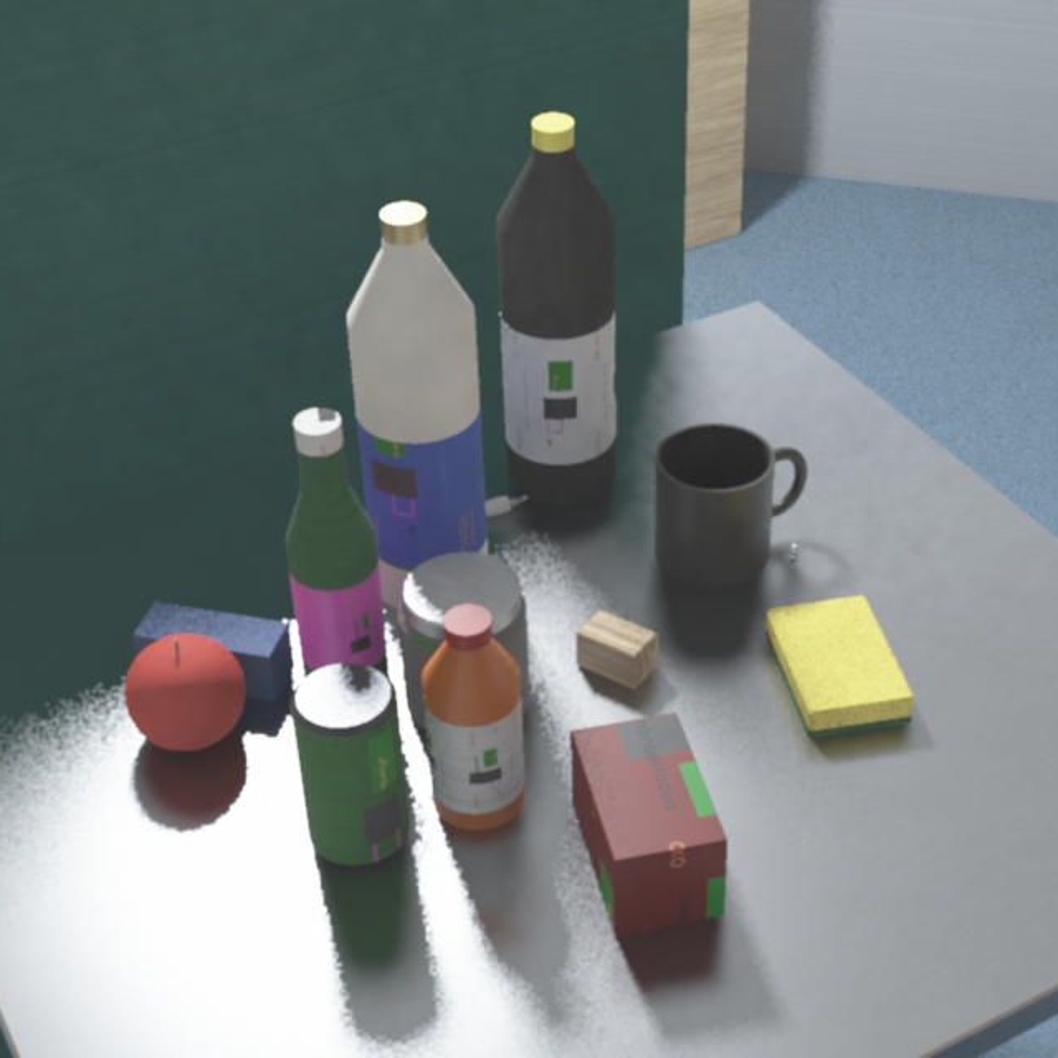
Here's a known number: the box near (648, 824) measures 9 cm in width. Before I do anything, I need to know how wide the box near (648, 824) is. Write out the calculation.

Real size ≈ 9.0 cm (from the question)
There's nothing to calculate: the width is 9.0 cm.
